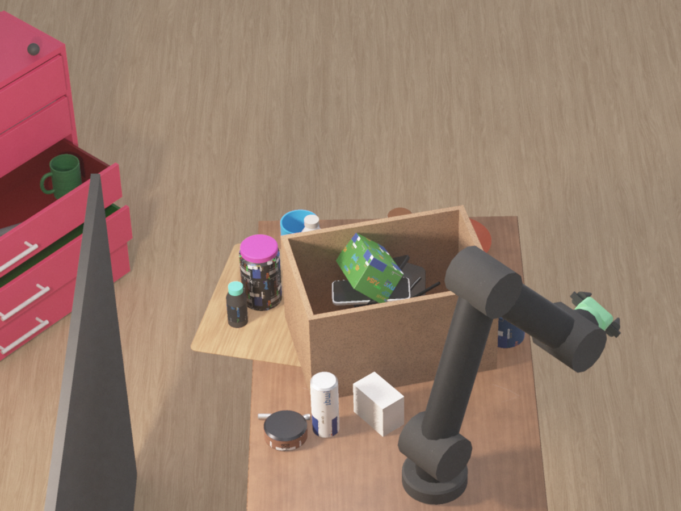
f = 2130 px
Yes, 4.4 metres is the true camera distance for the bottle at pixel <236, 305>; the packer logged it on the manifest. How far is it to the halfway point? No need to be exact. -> 2.2 metres.
